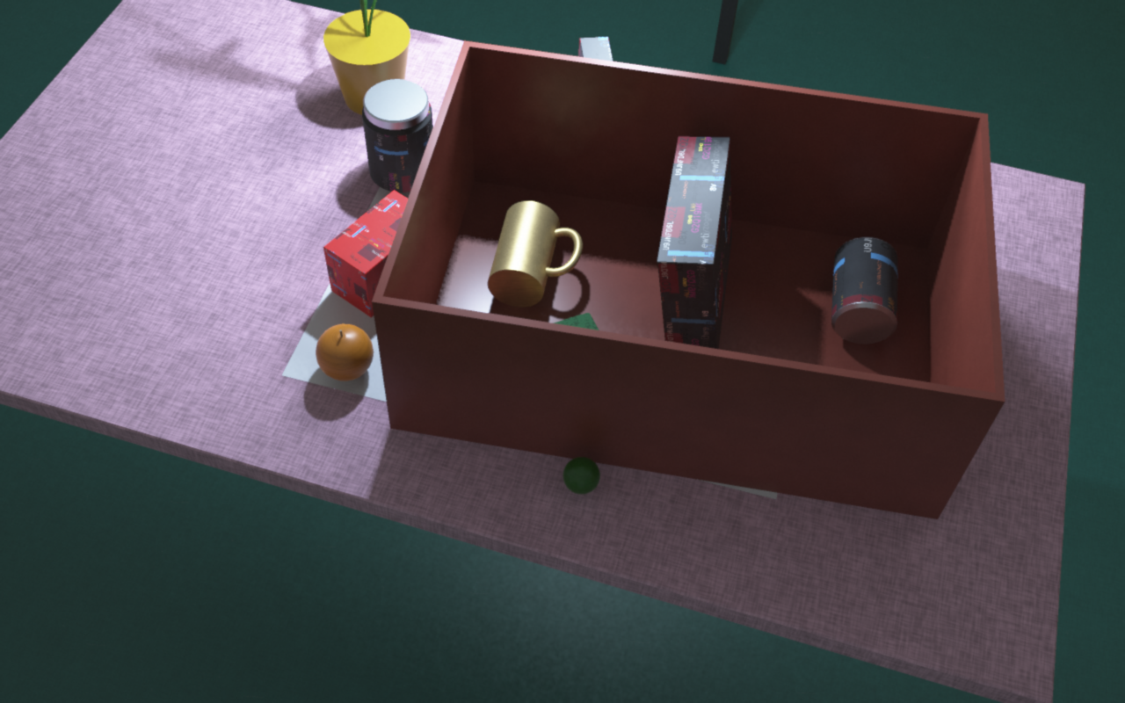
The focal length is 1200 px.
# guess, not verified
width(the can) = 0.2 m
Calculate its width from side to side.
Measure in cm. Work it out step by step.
Depth ≈ 139.0 cm
Opposite edges: (833, 290), (896, 290)
Size in pixels = 896 − 833 = 63 px
Actual size = depth × size in pixels / focal length = 139.0 × 63 / 1200 = 7.3 cm
